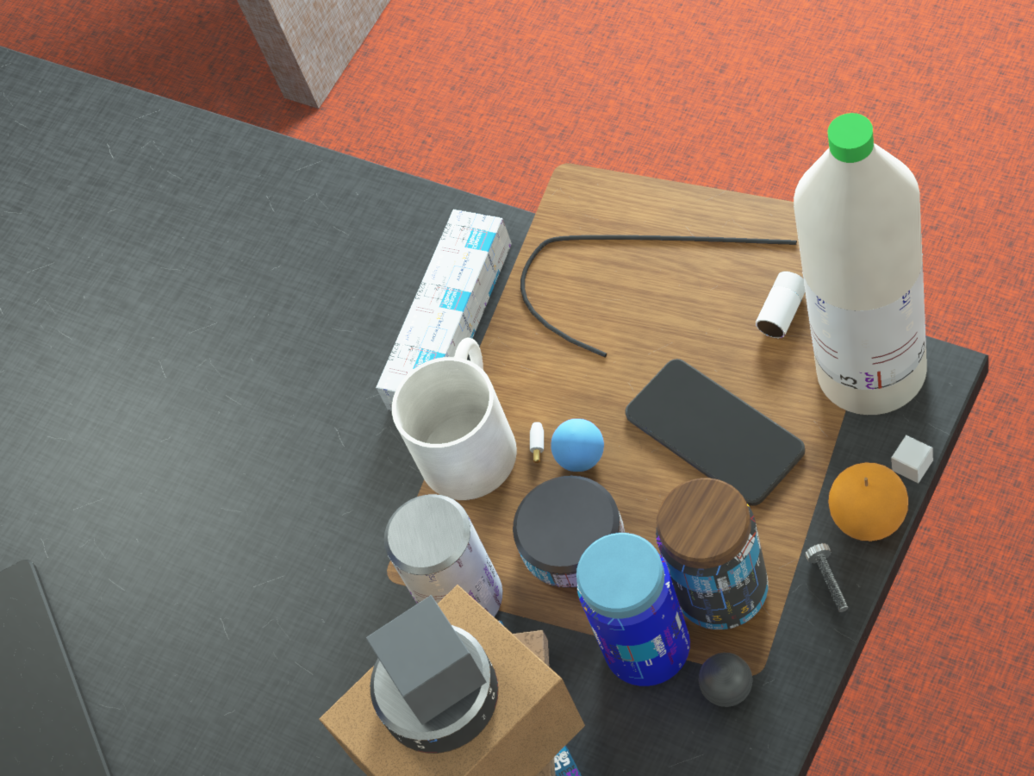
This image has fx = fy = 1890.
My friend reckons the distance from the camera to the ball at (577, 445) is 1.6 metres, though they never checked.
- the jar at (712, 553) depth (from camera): 1.3 metres
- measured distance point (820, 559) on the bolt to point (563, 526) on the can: 0.2 metres
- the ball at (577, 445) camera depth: 1.5 metres
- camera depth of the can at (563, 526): 1.5 metres
